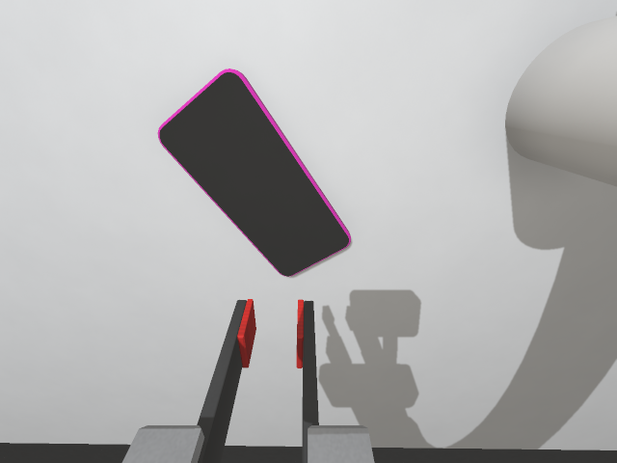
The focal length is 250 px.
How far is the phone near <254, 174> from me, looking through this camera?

about 18.6 cm

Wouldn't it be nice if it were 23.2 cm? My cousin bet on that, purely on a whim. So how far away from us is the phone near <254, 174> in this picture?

about 18.6 cm

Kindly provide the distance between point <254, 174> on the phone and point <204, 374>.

about 29.2 cm

